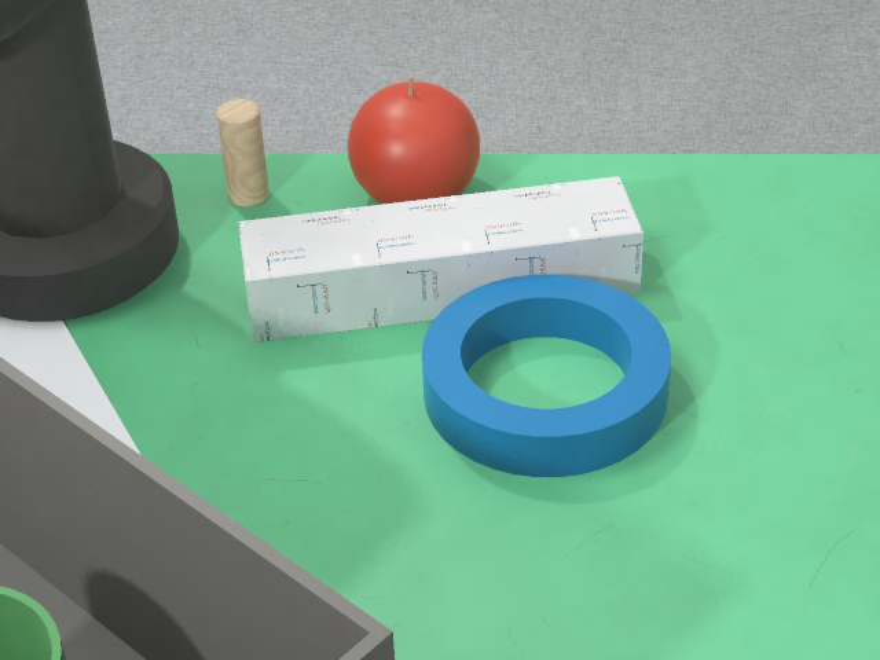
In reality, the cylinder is 20 mm wide.
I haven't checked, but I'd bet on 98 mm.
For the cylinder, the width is 20 mm.
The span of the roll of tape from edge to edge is 107 mm.
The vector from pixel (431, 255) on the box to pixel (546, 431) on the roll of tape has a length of 117 mm.
